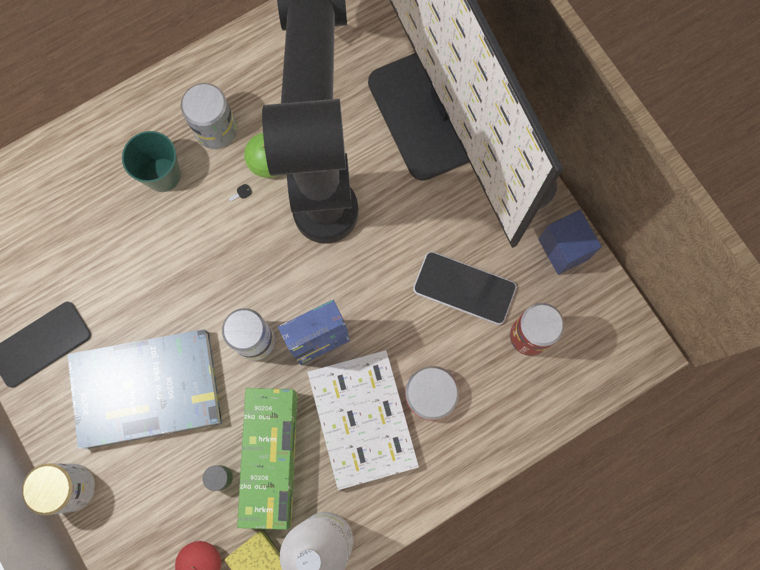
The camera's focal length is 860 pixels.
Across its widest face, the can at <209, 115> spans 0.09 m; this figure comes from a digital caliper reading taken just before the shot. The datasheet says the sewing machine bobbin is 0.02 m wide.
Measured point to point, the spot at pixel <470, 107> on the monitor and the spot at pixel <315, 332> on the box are 0.51 m apart.
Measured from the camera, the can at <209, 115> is 1.77 m away.
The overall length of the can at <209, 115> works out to 0.15 m.
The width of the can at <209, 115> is 0.09 m.
